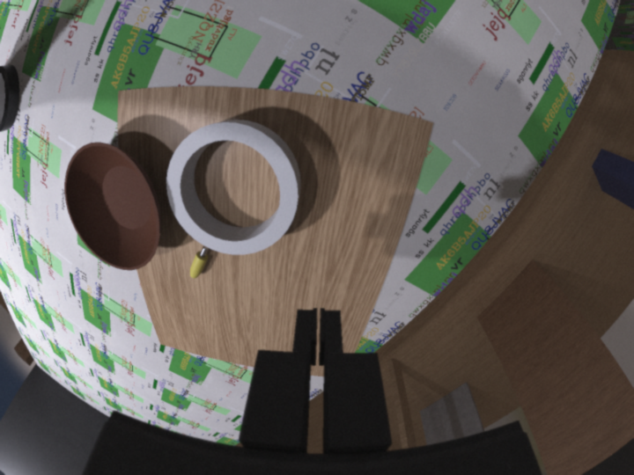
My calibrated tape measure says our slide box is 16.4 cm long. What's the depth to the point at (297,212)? 20.8 cm
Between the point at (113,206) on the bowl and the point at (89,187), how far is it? 3.2 cm
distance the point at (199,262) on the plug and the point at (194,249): 1.6 cm
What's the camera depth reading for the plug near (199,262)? 22.1 cm
